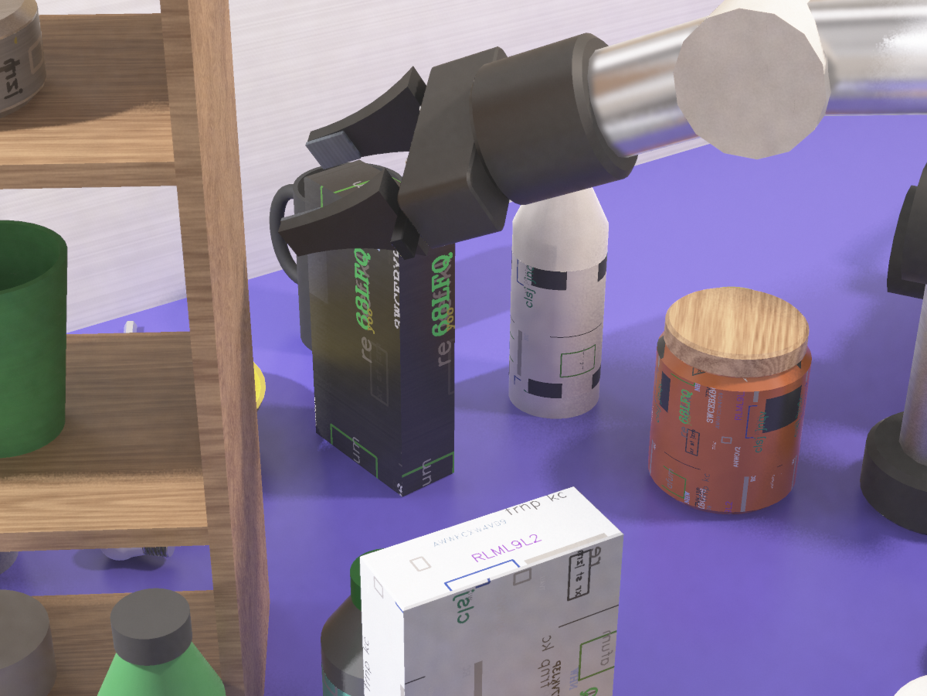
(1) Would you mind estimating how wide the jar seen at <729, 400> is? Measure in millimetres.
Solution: 83 mm.
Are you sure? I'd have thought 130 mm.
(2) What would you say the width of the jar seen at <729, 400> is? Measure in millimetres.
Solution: 83 mm.
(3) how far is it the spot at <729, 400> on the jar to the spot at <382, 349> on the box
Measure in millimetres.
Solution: 191 mm.
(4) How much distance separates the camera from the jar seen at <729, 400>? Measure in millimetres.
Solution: 877 mm.
